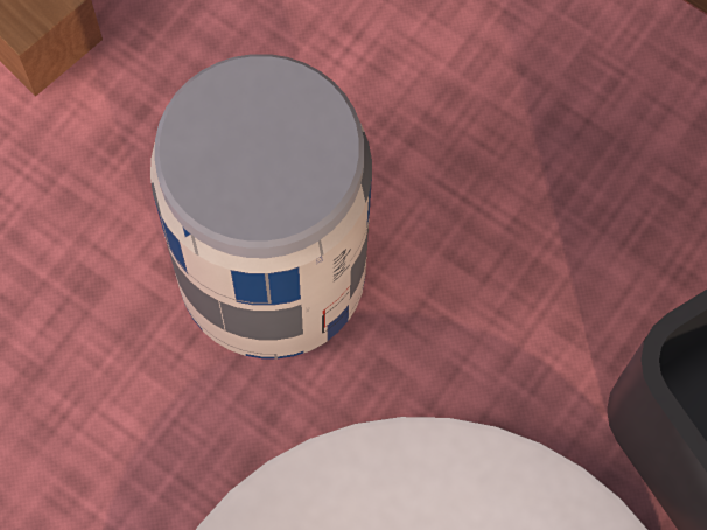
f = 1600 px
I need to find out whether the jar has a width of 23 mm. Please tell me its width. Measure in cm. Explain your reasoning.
Depth ~ 60.8 cm
Opposite edges: (156, 206), (369, 206)
Size in pixels = 369 - 156 = 213 px
Actual size = depth * size in pixels / focal length = 60.8 * 213 / 1600 = 8.1 cm
